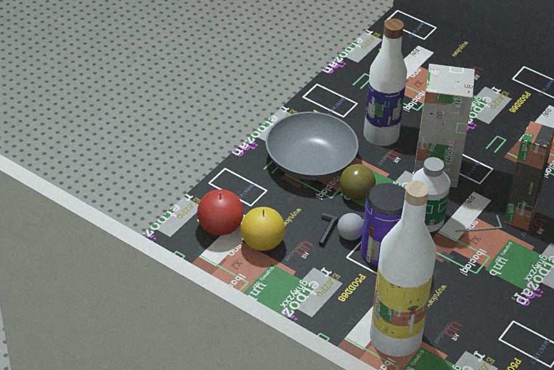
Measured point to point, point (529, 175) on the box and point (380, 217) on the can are 0.25 m apart.
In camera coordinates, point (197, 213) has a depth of 2.08 m.
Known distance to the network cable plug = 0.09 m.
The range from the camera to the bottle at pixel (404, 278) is 1.83 m.
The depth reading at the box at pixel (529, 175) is 2.06 m.
